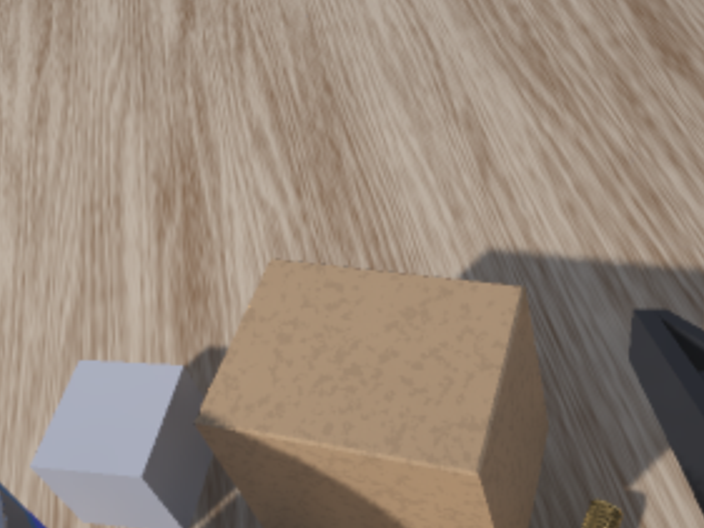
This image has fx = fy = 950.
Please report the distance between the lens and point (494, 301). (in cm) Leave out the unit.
25.3
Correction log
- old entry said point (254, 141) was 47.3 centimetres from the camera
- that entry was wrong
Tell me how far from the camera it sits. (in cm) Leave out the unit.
43.4
